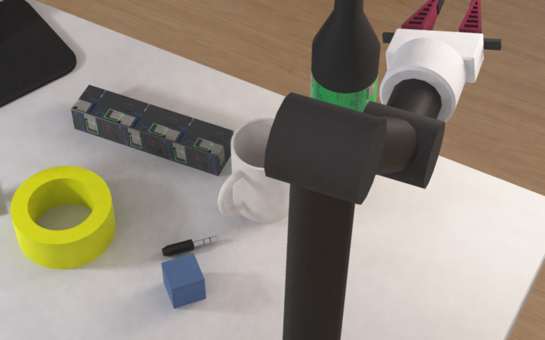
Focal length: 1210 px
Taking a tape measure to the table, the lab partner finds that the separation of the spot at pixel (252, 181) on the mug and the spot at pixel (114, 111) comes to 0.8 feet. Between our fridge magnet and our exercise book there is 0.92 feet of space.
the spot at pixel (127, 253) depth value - 4.9 feet.
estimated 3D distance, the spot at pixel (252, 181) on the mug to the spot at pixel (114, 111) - 0.8 feet.
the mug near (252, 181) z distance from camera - 4.8 feet.
